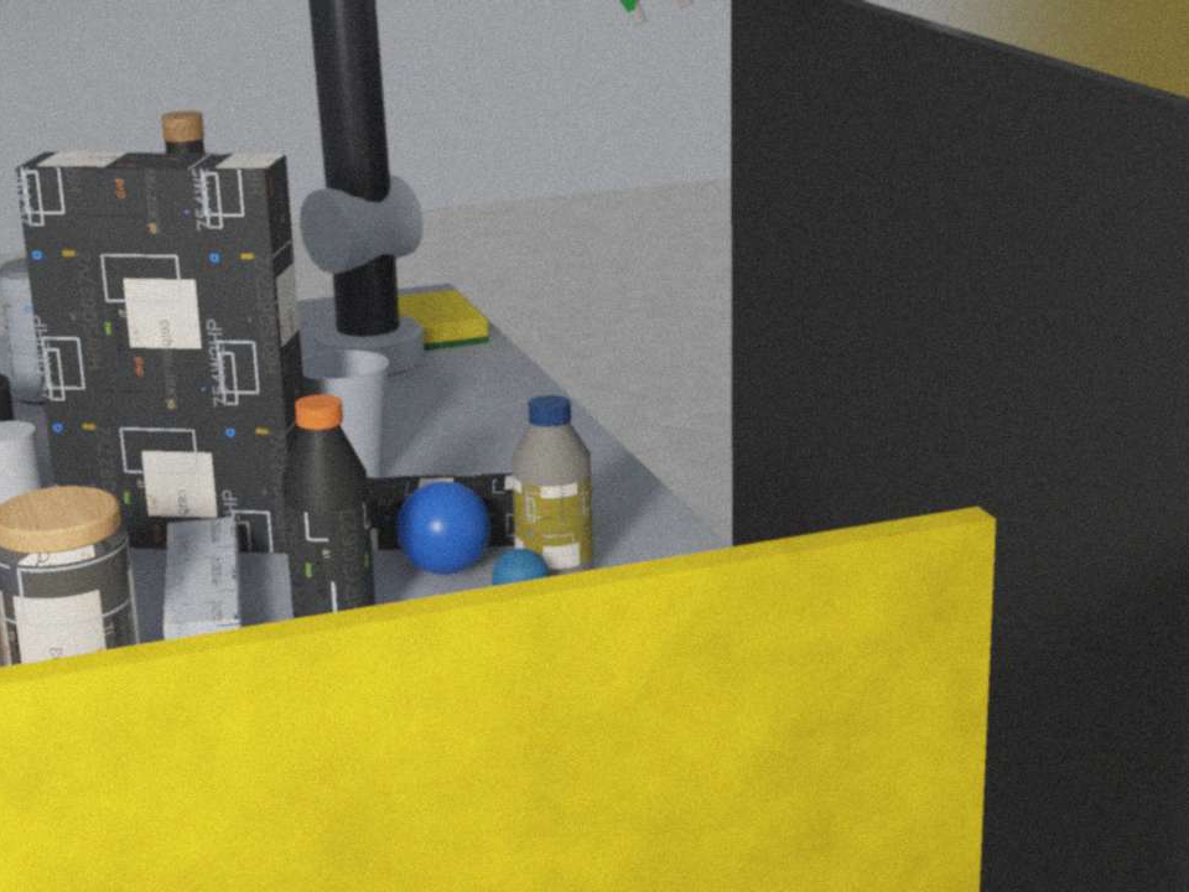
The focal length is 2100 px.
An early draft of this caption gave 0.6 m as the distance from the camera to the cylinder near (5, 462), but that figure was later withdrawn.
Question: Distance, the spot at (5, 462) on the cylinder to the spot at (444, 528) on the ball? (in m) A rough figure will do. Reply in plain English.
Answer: A string stretched from the spot at (5, 462) on the cylinder to the spot at (444, 528) on the ball would measure 0.4 m.

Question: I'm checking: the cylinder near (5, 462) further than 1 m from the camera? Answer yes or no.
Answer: yes

